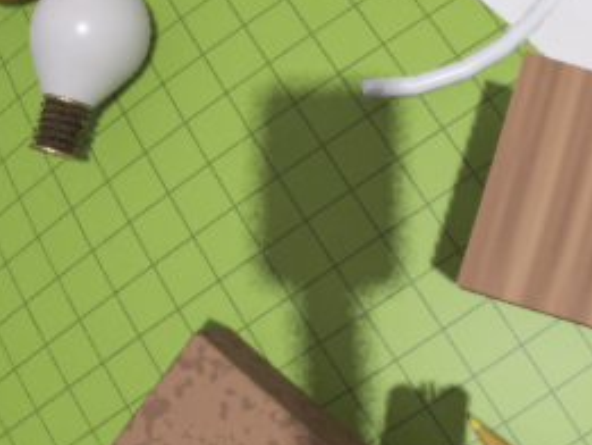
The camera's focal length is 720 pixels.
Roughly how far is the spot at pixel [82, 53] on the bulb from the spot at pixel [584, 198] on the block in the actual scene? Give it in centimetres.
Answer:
The distance is about 14.3 centimeters.
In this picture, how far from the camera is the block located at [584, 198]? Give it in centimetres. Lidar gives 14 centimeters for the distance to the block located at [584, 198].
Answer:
The answer is 14 centimeters.
